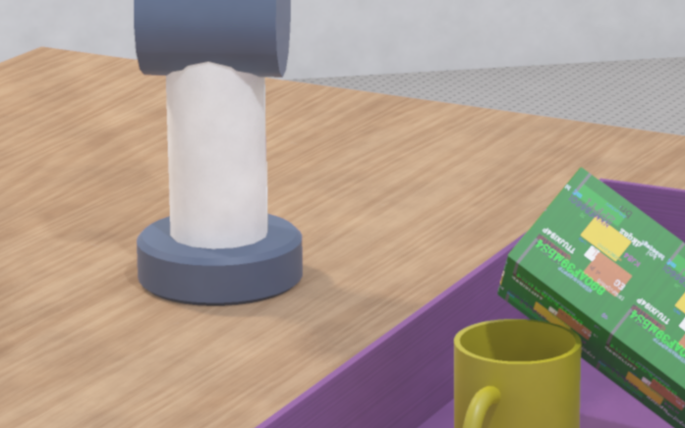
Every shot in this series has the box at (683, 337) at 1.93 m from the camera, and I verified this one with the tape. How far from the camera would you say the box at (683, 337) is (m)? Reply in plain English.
It's 1.93 m away.

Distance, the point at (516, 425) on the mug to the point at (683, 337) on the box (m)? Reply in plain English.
Straight line: 0.13 m.

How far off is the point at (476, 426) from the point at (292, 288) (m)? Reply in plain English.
I get 0.6 m.

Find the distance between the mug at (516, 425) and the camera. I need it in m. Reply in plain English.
The depth is 1.93 m.

